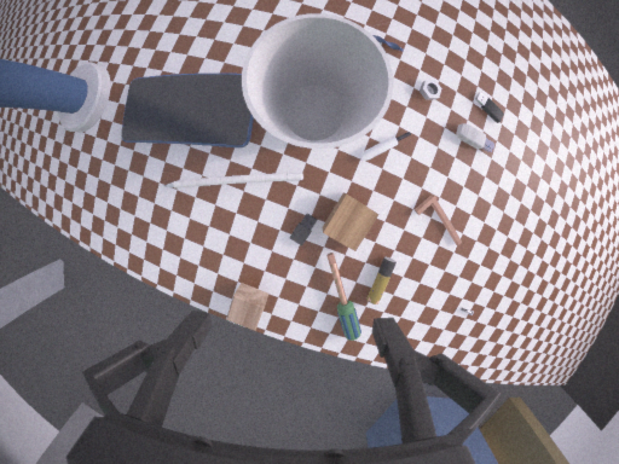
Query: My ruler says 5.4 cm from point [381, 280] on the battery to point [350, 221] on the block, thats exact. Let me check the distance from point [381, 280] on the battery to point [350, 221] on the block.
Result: 5.4 cm
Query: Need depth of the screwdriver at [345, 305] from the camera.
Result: 19.4 cm
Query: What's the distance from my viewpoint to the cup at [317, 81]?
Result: 15.8 cm
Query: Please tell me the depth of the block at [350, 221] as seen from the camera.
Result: 17.3 cm
